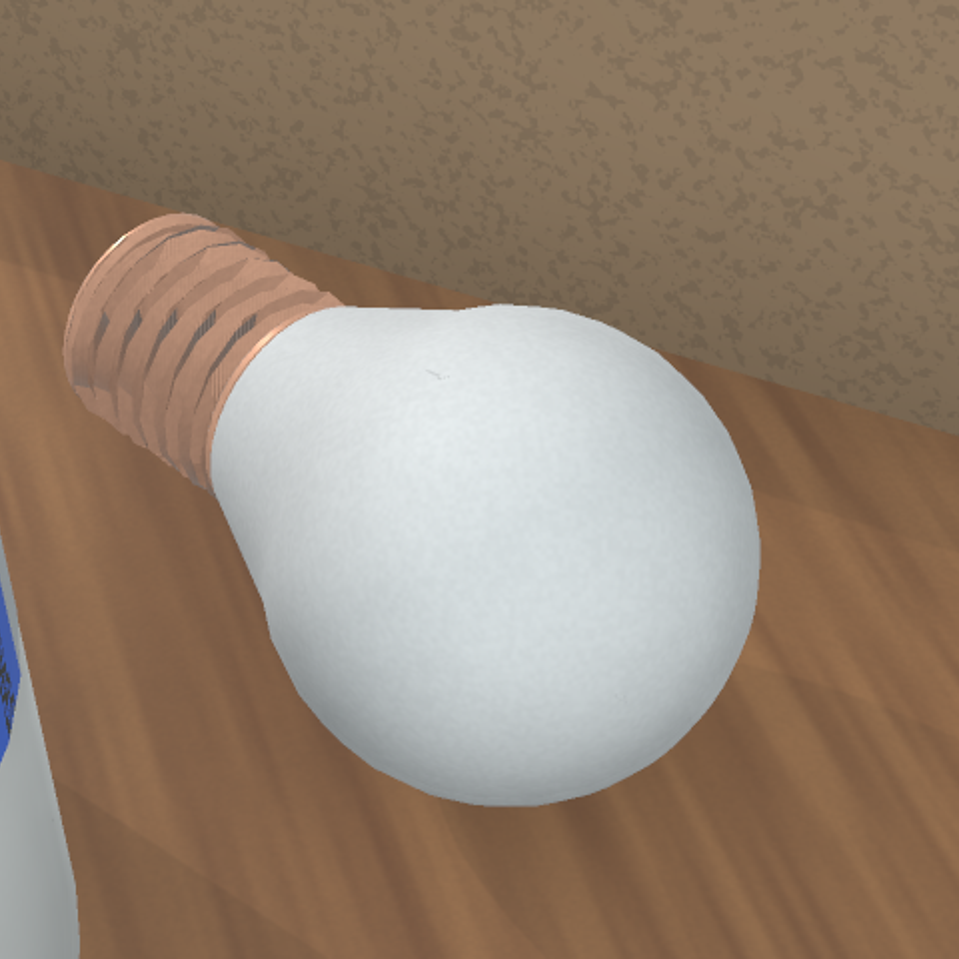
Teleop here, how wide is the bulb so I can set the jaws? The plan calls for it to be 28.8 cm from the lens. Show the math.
Depth ≈ 22.6 cm
Edge pixels: (340, 740), (451, 310)
Size in pixels = √((451 − 340)² + (740 − 310)²) = 444 px
Focal length ≈ 2340 px
Physical size = depth × size in pixels / focal length = 22.6 × 444 / 2340 = 4.3 cm
